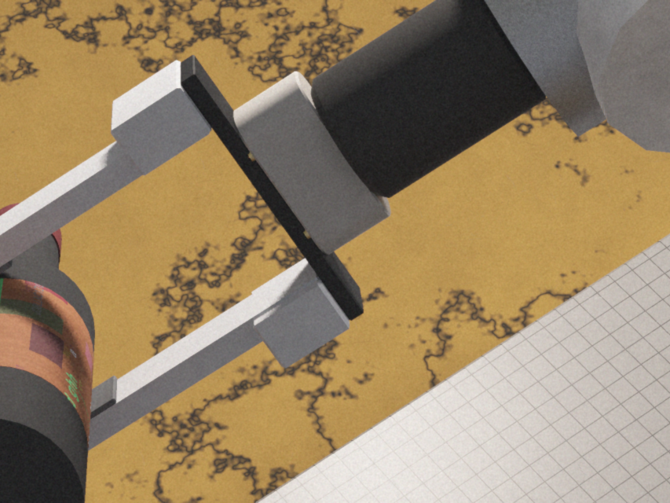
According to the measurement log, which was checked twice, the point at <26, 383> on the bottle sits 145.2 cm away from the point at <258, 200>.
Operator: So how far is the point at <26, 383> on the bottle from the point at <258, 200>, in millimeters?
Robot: 1452 mm
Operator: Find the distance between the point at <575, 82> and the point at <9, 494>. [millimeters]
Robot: 226 mm
